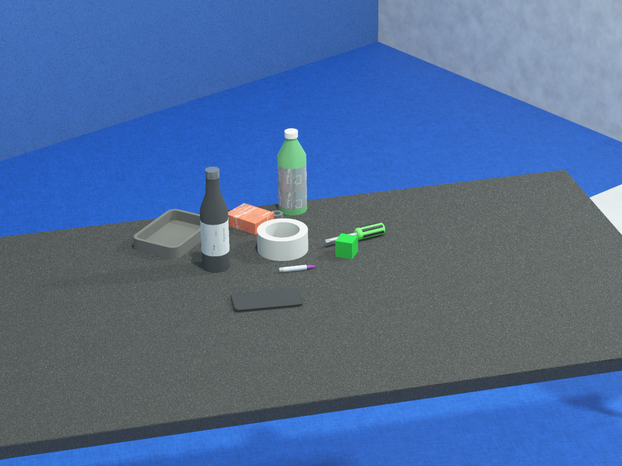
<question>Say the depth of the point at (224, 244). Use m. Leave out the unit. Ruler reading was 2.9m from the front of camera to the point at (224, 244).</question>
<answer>2.9</answer>
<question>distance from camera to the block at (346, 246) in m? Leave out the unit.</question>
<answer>2.9</answer>
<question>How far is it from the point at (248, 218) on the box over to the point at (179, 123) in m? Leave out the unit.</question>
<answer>2</answer>
